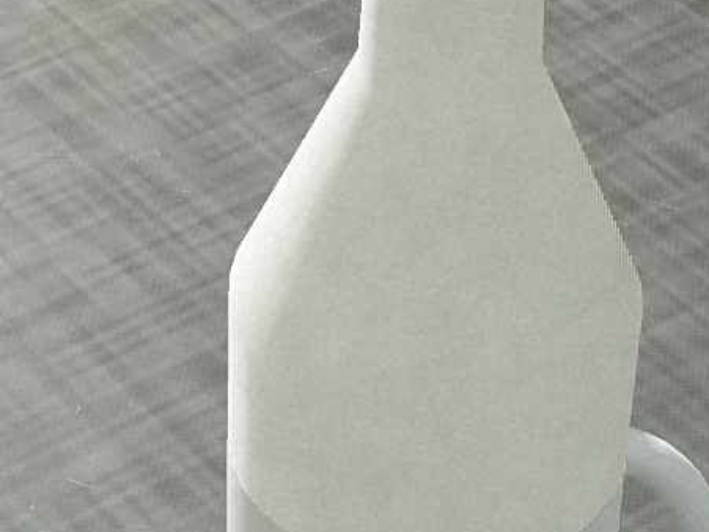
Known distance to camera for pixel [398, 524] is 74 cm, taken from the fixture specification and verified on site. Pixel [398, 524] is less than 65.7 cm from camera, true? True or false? false
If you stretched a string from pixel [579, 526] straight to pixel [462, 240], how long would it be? roughly 8.8 cm
